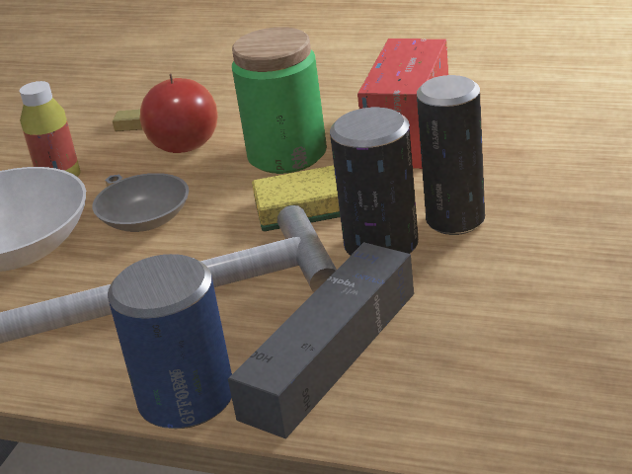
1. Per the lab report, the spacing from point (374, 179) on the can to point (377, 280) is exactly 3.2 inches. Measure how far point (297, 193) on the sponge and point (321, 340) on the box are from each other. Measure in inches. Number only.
8.6
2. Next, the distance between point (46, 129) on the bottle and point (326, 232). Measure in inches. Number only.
11
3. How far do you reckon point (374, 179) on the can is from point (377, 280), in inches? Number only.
3.2
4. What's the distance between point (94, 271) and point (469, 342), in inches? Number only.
12.4
